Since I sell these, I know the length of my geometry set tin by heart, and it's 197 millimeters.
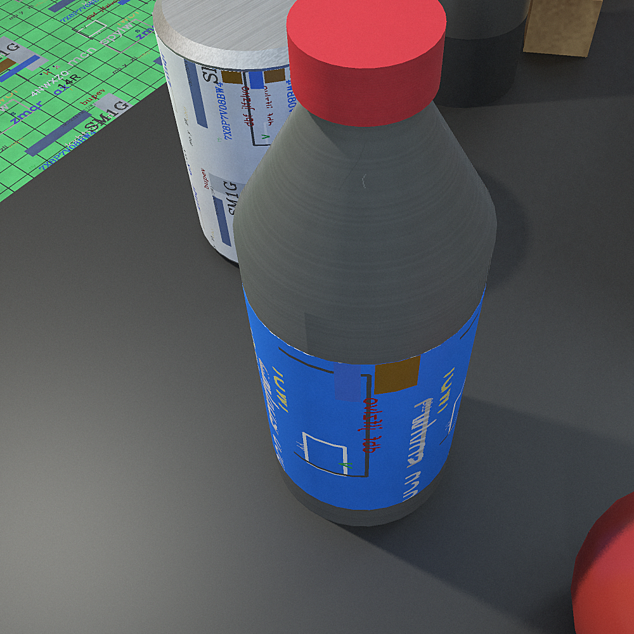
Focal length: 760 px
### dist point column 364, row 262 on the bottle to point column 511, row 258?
188 millimeters.

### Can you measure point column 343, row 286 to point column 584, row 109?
278 millimeters.

